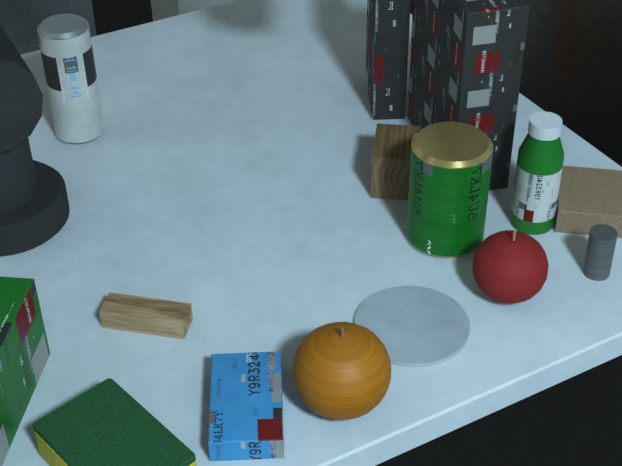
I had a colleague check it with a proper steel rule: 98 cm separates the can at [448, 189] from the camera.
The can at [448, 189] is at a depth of 98 cm.
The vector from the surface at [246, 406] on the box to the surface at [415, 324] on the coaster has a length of 18.1 cm.
